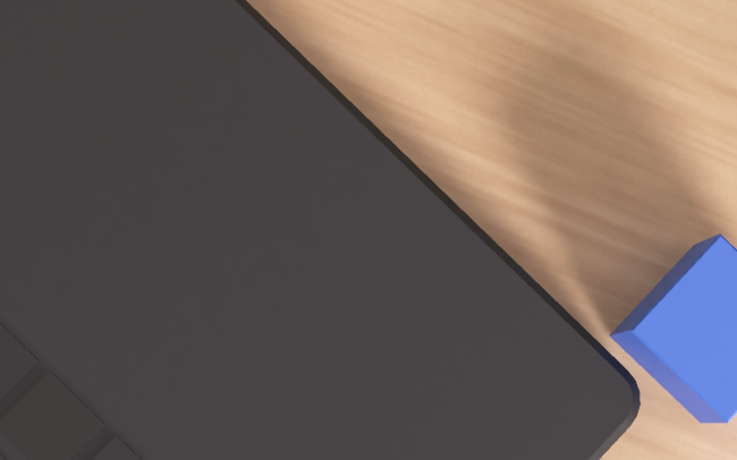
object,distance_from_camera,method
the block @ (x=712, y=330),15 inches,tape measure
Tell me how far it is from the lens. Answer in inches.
15
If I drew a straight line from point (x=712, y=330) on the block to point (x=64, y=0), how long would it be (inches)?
5.8
